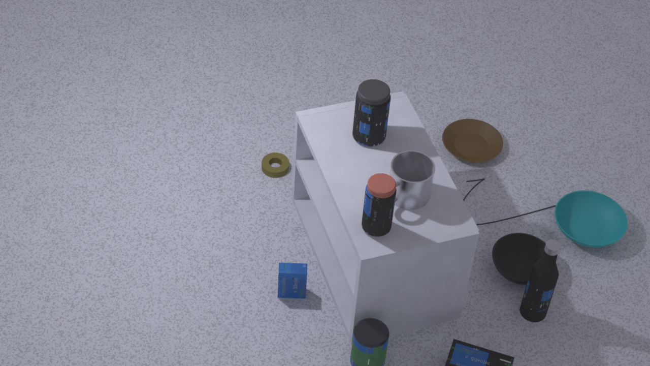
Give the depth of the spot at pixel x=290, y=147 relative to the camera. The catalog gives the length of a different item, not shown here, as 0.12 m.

Close to 2.93 m.

